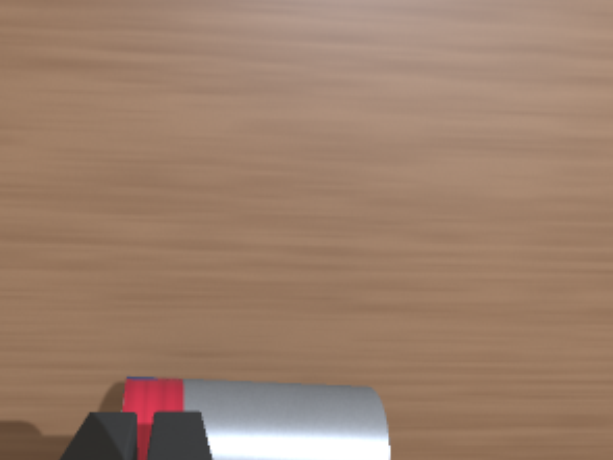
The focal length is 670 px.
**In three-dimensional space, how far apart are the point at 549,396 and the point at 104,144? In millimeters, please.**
Around 136 mm

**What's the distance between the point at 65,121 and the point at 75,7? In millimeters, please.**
Around 24 mm

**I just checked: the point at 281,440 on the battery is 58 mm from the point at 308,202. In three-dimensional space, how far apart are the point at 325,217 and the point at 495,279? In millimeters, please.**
Around 48 mm

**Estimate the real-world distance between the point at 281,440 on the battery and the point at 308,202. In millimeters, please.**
58 mm

